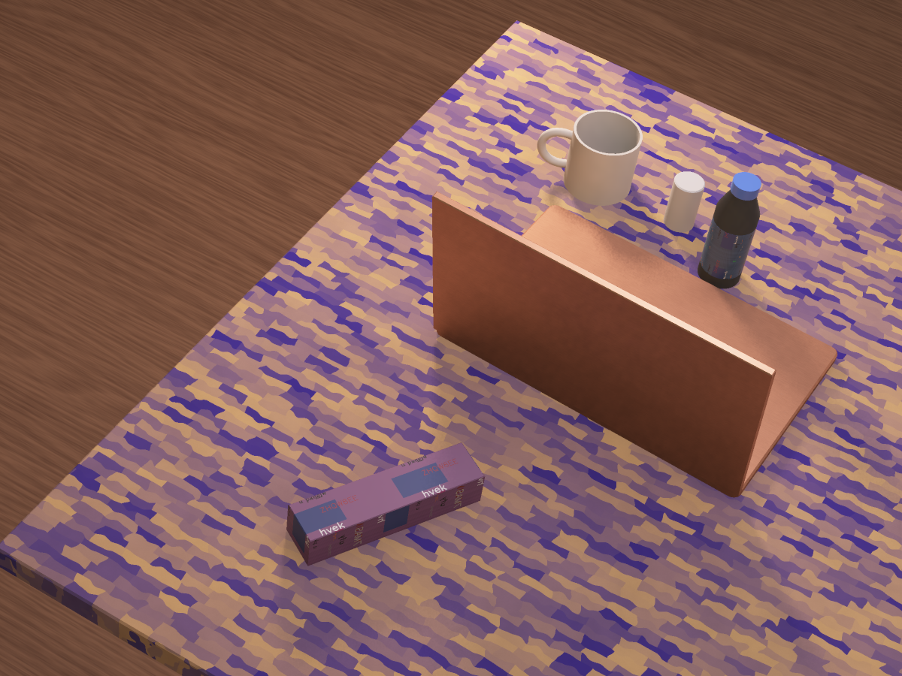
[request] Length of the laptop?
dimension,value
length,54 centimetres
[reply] 54 centimetres
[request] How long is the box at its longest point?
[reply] 25 centimetres
